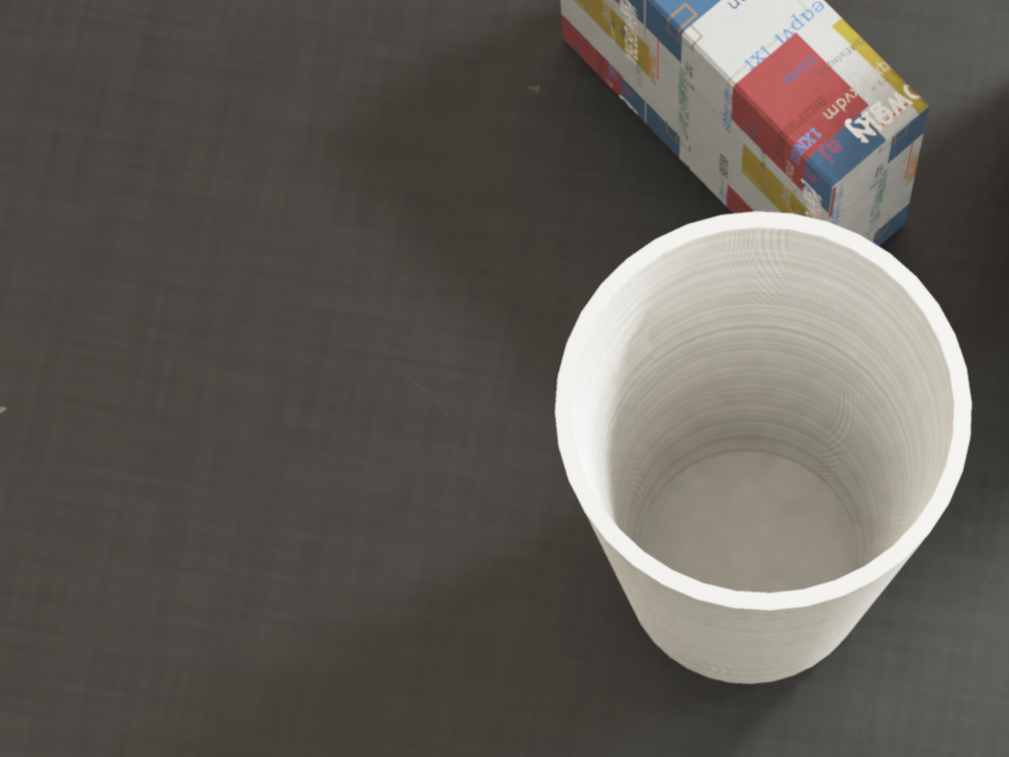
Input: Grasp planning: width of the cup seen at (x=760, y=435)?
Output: Around 0.075m
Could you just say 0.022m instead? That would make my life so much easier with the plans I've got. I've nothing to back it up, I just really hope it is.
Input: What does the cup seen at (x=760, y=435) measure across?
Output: Around 0.075m
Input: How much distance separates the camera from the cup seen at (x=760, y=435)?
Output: Around 0.709m
